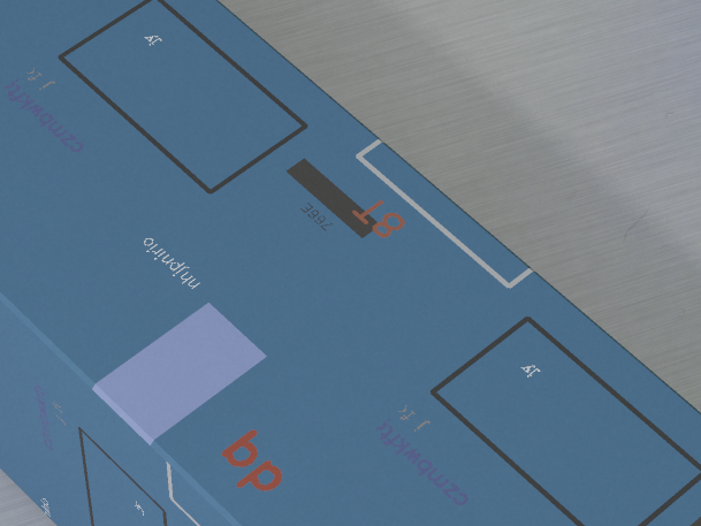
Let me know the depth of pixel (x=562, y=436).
Around 43.2 cm
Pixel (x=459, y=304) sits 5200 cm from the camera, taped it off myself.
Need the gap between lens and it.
That 5200 cm doesn't fit this picture. I'd estimate 44.7 cm.
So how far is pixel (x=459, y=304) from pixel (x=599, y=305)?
Around 8.8 cm
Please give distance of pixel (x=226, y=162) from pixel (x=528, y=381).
Around 6.9 cm
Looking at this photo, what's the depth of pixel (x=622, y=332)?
Around 52.6 cm
